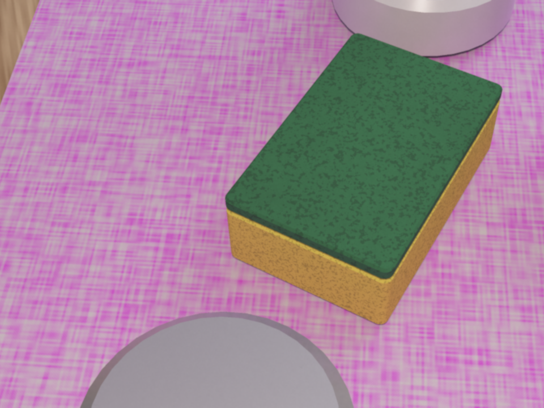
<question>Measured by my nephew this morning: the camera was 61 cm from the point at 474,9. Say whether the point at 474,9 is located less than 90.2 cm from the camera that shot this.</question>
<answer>yes</answer>
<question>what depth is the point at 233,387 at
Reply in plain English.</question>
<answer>Measured from the camera, the point at 233,387 is 30.8 cm away.</answer>
